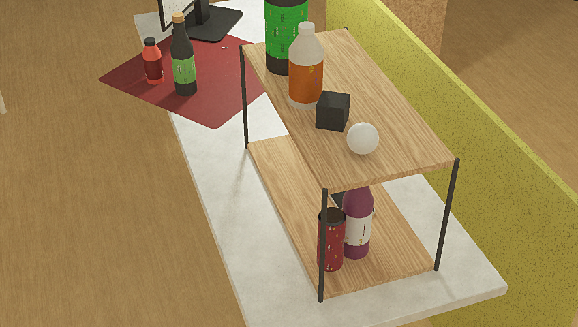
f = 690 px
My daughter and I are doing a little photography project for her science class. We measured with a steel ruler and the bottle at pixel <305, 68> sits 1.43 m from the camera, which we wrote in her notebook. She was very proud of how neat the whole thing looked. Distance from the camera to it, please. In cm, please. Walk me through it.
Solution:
Distance from the camera = 143.0 cm (your figure)
There's nothing to calculate: the depth is 143.0 cm.
